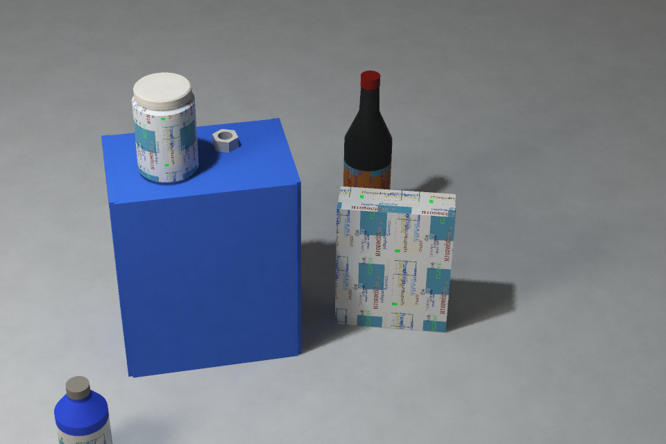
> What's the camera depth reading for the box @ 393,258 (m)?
1.86 m
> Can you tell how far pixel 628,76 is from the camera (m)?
2.56 m
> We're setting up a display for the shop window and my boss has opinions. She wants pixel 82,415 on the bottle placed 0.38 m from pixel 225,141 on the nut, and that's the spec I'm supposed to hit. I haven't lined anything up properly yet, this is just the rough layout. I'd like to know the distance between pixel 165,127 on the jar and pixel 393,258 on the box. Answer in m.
0.41 m
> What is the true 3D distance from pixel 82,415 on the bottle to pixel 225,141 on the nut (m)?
0.42 m
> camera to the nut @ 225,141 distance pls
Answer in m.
1.75 m
